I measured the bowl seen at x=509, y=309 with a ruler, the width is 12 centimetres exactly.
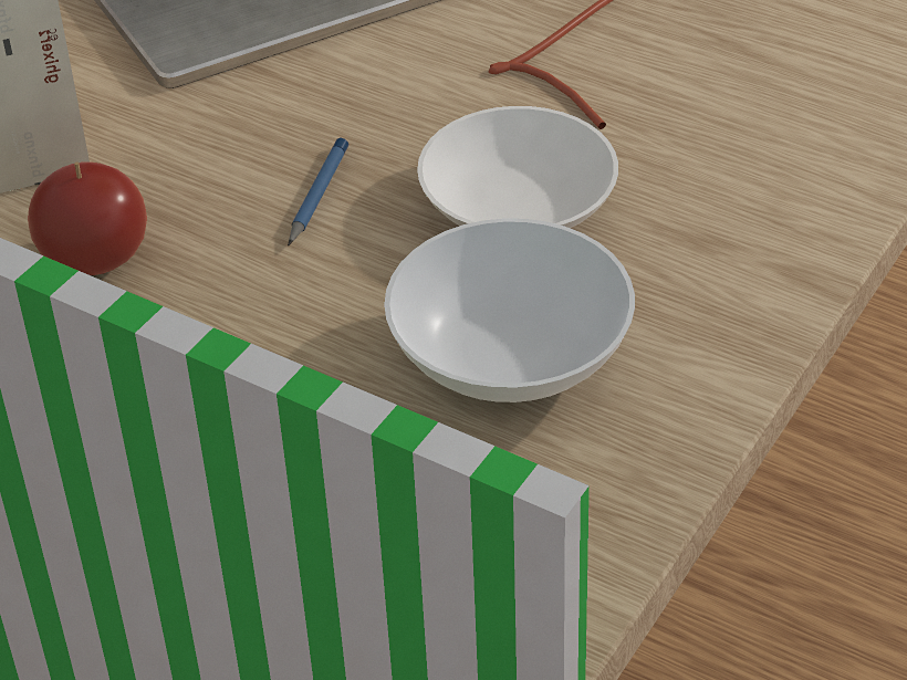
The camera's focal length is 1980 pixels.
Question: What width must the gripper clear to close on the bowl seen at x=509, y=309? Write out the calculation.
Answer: Actual span: about 12.0 cm, as given
Answer: 12.0 cm
